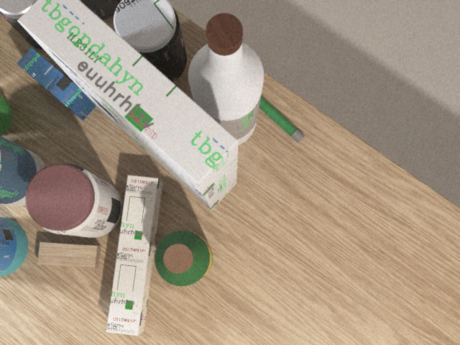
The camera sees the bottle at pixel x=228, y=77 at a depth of 52 cm.
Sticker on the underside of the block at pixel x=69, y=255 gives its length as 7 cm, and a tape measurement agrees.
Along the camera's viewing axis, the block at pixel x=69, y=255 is 65 cm out.
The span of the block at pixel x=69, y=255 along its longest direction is 7 cm.
